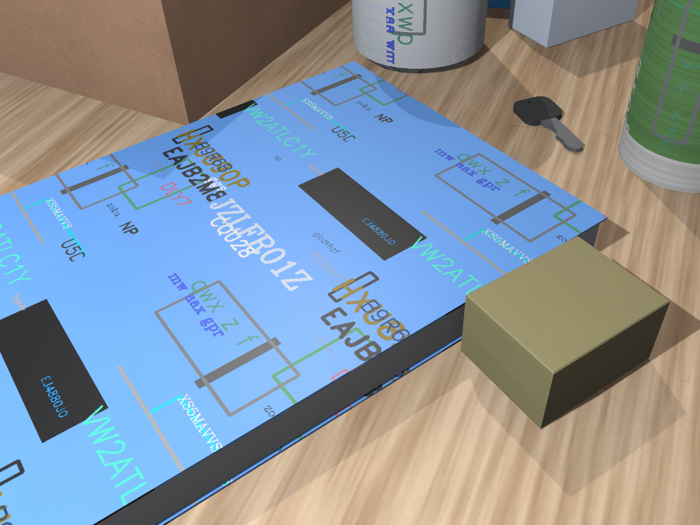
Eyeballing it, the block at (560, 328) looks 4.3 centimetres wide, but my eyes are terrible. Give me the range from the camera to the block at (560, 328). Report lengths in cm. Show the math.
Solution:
Real size ≈ 5.9 cm
Endpoints: (485, 374), (634, 276)
Size in pixels = √((634 − 485)² + (374 − 276)²) = 178 px
Focal length ≈ 710 px
Distance = focal length × real size / size in pixels = 710 × 5.9 / 178 = 23.5 cm
